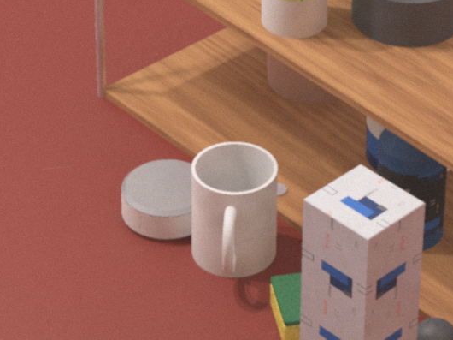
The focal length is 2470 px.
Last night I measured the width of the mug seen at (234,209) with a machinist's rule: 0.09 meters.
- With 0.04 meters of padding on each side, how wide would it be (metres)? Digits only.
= 0.17
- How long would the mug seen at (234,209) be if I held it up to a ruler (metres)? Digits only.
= 0.14
